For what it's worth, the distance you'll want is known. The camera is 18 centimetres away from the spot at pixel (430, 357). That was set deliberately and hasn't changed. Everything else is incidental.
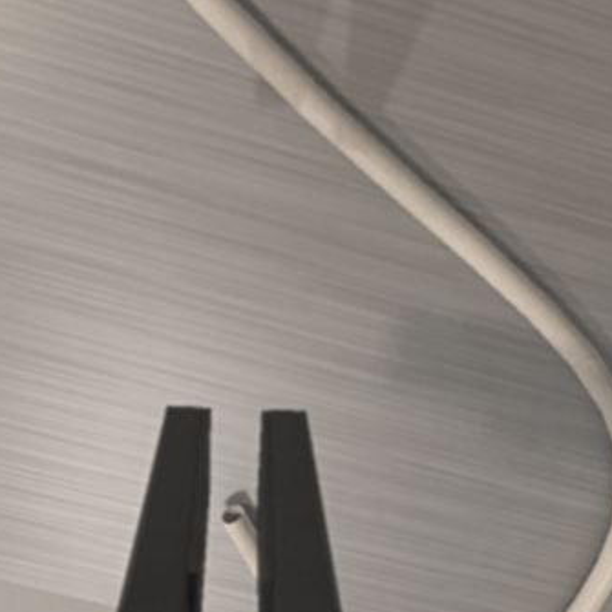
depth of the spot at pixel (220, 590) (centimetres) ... 22
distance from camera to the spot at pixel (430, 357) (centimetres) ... 18
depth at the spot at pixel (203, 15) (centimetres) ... 13
